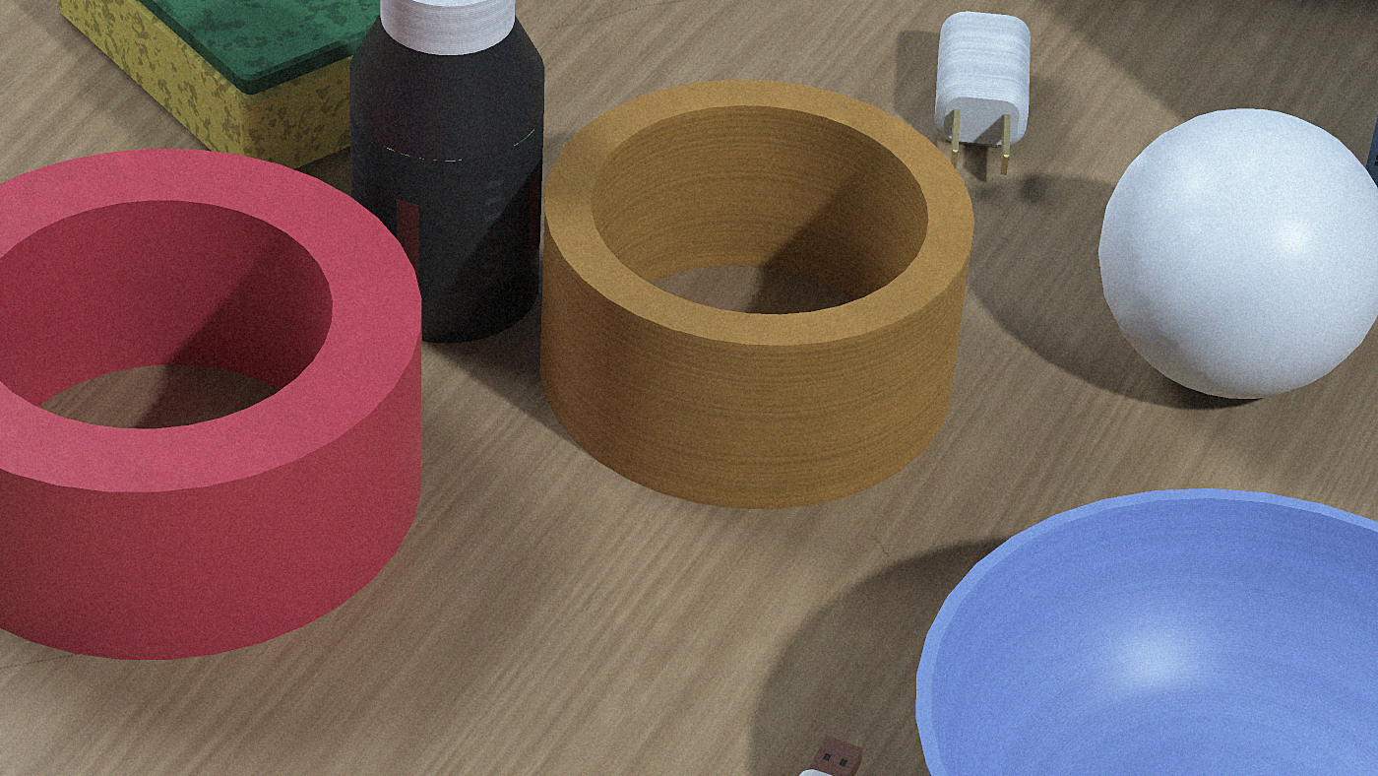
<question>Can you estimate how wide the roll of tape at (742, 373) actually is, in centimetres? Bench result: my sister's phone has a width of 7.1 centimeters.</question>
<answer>9.4 centimeters.</answer>
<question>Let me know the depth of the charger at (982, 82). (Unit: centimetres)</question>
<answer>83.1 centimeters.</answer>
